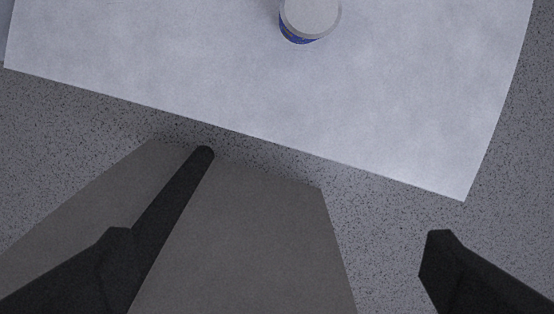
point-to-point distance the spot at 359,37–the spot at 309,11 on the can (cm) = 15
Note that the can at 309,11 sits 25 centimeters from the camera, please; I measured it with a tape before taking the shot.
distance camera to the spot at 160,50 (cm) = 37
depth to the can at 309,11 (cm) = 25
